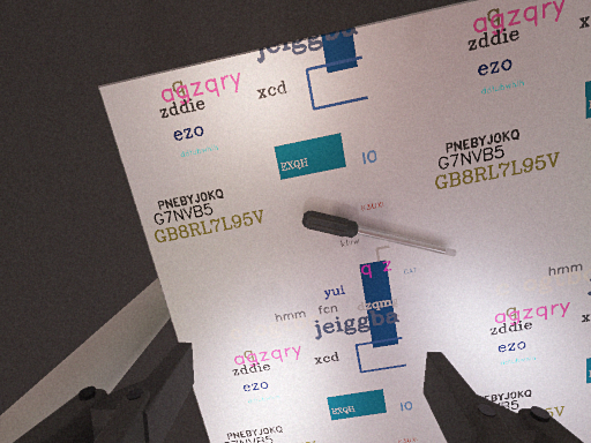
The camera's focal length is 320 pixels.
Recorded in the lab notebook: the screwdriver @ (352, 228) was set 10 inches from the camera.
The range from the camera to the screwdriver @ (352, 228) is 10 inches.
